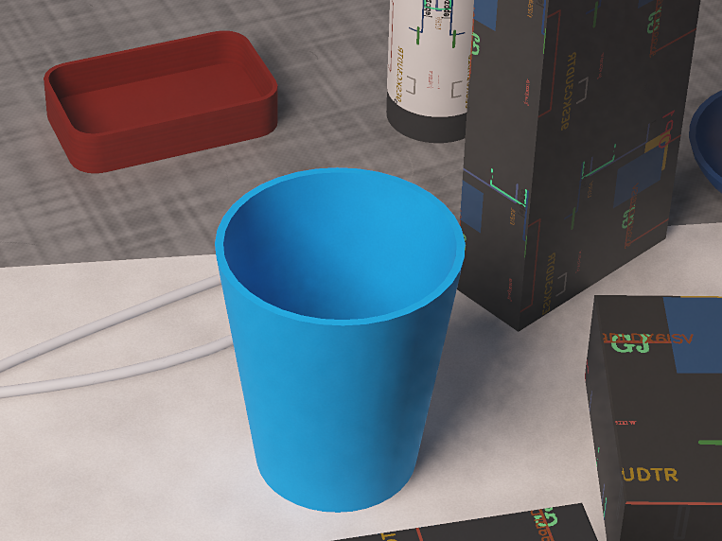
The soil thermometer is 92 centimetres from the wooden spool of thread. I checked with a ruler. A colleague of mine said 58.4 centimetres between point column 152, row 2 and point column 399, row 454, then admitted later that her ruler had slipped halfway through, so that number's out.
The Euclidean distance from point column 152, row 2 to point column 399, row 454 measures 36.8 centimetres.
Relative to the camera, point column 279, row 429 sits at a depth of 75.8 centimetres.
